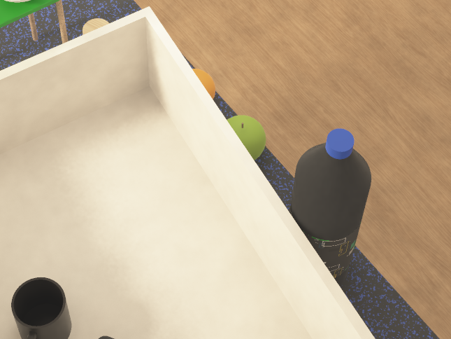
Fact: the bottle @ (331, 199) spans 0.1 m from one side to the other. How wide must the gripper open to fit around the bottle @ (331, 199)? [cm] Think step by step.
True size = 10.0 cm (from the question)
There's nothing to calculate: the width is 10.0 cm.
